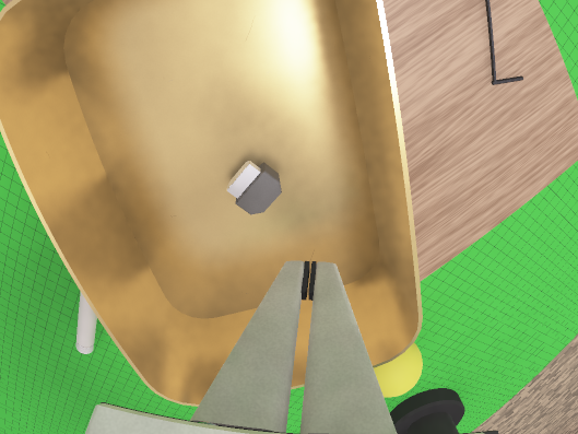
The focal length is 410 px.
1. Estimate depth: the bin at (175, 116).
23.3cm.
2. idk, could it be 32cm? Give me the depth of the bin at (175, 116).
23.3cm.
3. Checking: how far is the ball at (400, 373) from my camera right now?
29.1cm.
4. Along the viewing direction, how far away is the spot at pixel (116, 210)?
25cm.
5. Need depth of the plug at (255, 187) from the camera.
24.2cm.
